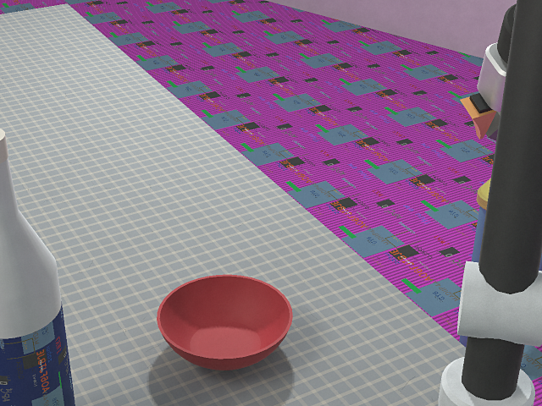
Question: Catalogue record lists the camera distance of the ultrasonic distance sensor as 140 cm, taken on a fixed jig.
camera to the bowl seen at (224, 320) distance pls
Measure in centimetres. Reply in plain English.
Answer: About 93.8 cm.

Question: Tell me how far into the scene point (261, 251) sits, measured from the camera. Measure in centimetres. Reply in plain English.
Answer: Roughly 105.6 cm from the viewpoint.

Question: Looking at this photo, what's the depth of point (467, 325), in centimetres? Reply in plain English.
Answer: 75.6 cm.

